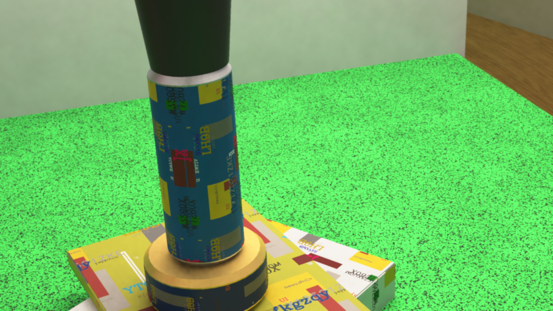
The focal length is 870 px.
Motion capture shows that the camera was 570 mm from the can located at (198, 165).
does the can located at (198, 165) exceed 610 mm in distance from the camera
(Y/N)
N
